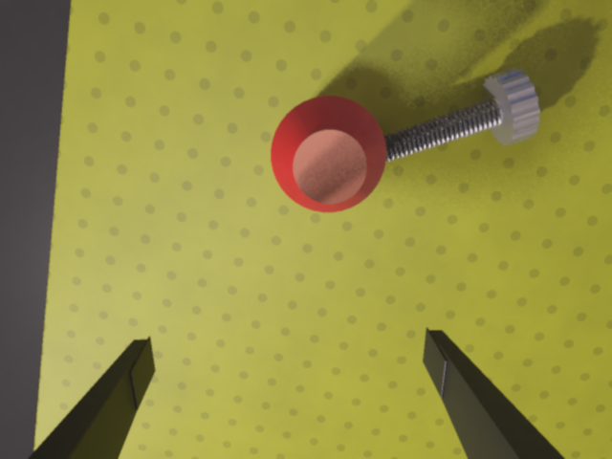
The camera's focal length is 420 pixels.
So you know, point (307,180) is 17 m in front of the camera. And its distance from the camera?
Roughly 17 cm. The 17 m figure must have the wrong number or unit.
